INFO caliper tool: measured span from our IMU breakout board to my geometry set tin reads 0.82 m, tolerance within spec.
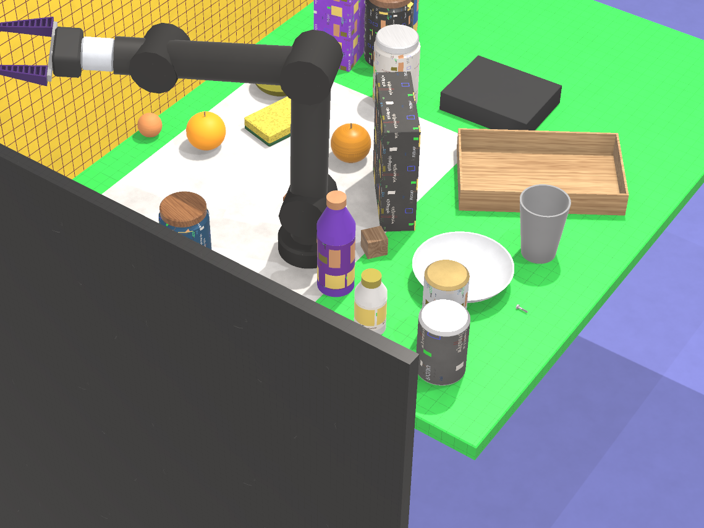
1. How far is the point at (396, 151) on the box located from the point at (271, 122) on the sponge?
The distance is about 0.4 m.
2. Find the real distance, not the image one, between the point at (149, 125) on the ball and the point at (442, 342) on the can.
Close to 0.7 m.
